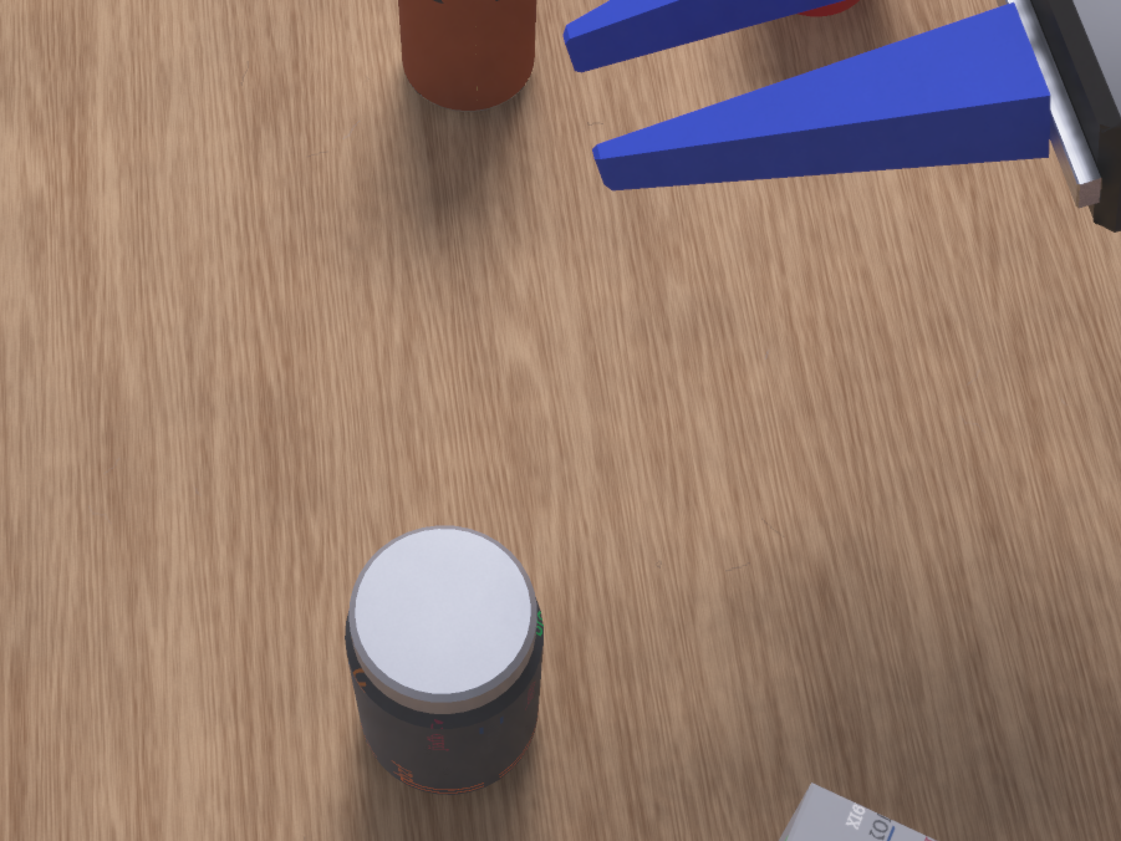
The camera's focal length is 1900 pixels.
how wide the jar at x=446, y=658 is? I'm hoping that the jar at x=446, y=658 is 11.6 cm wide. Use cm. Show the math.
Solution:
Depth ≈ 56.6 cm
Edge pixels: (348, 659), (541, 659)
Apparent span = 541 - 348 = 193 px
Physical span = depth · apparent span / focal length = 56.6 · 193 / 1900 = 5.7 cm
